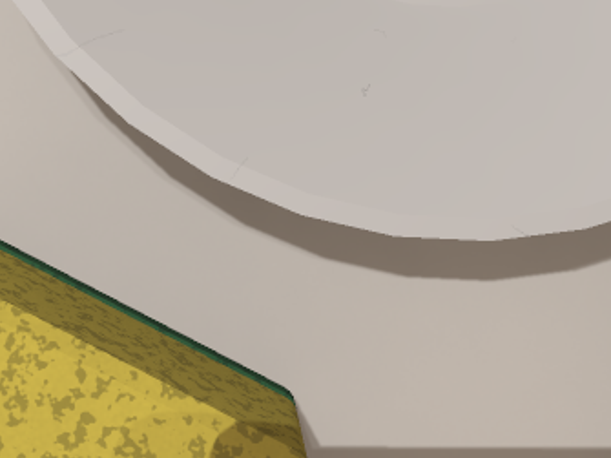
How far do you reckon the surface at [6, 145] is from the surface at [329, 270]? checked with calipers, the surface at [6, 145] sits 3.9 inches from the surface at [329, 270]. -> 3.9 inches.
